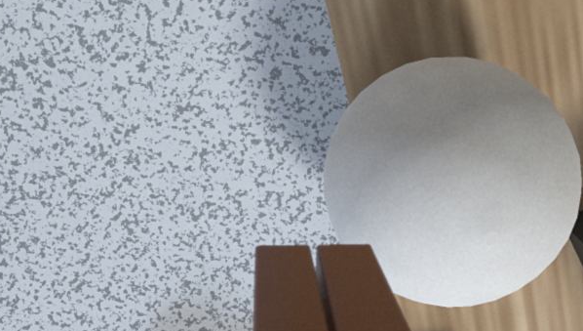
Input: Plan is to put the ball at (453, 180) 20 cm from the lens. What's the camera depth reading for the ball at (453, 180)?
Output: 15.2 cm
